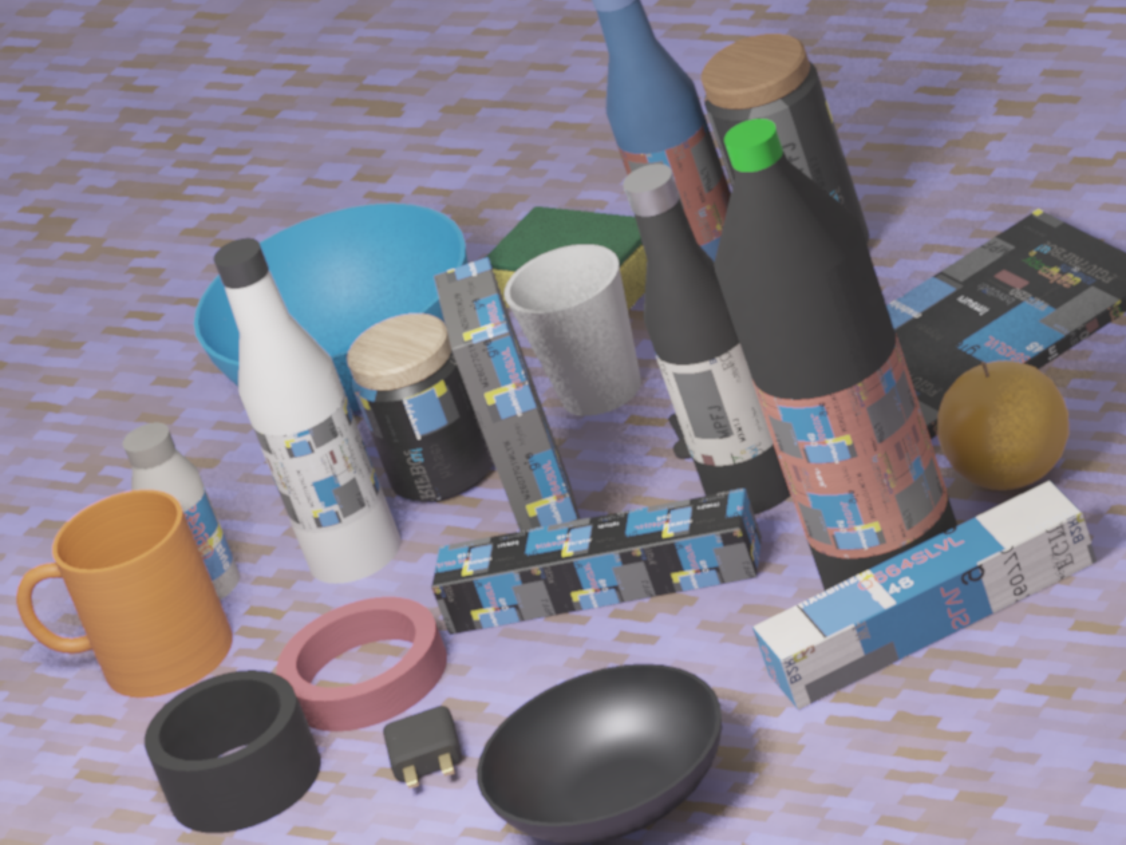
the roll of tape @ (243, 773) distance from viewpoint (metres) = 3.44
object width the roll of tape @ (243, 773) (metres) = 0.09
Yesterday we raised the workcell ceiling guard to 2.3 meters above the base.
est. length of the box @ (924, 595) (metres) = 0.2
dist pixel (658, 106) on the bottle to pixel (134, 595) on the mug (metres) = 0.47
